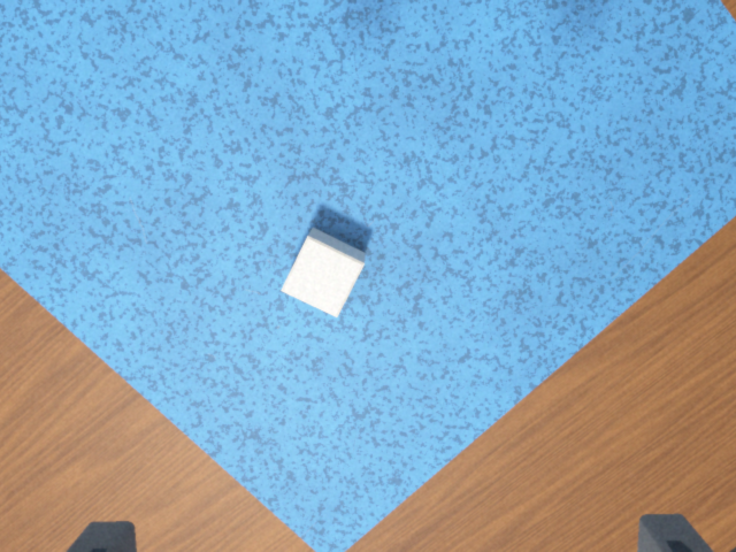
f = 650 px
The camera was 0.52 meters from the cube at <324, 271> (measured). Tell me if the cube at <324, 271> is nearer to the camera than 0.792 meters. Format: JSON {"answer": true}
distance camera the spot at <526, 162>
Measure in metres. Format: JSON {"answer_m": 0.55}
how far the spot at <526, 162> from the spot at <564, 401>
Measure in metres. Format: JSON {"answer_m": 0.224}
